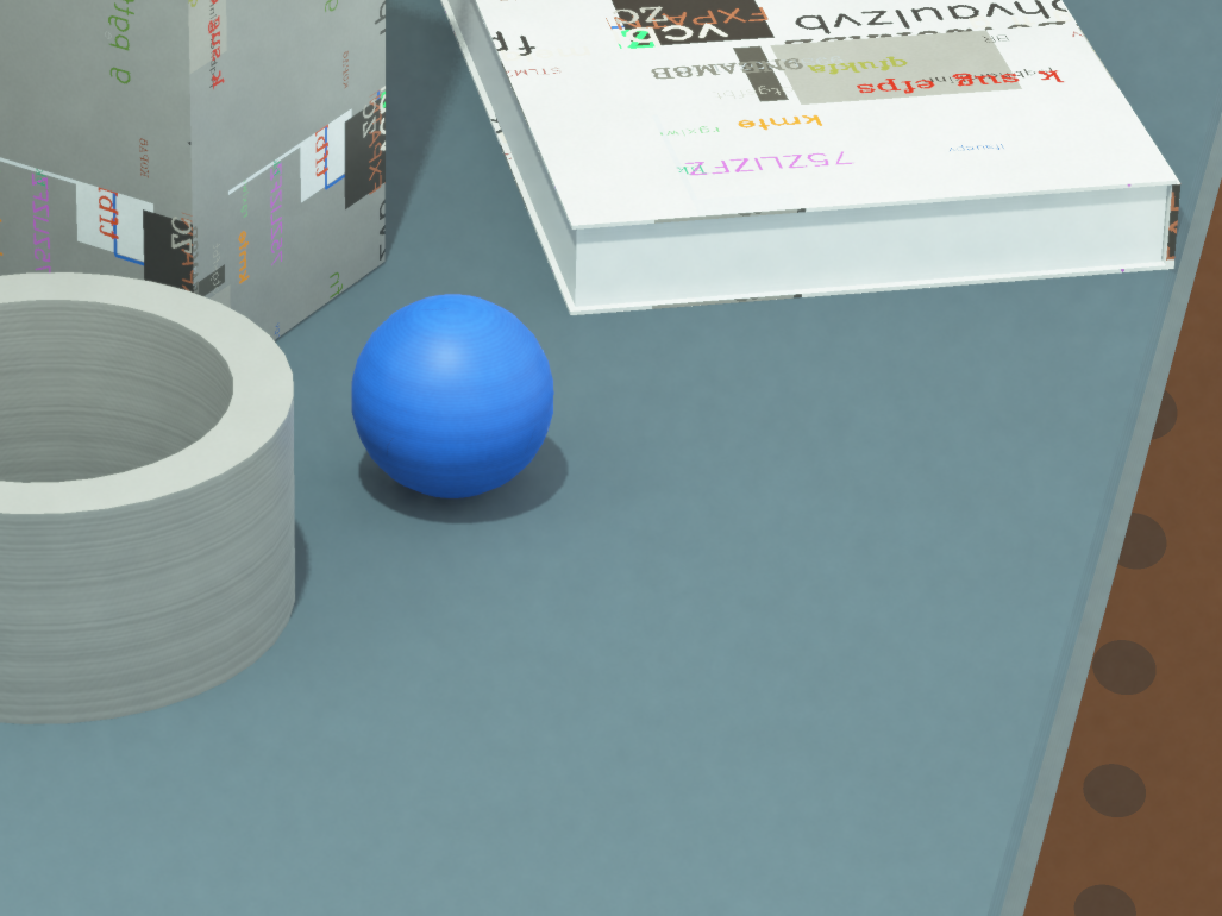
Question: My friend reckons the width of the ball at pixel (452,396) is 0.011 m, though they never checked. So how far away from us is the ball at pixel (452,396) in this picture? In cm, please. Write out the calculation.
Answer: True size ~ 4.2 cm
Opposite edges: (351, 396), (552, 396)
Apparent size = 552 - 351 = 201 px
Focal length ~ 5450 px
Depth = focal length * true size / apparent size = 5450 * 4.2 / 201 = 113.9 cm
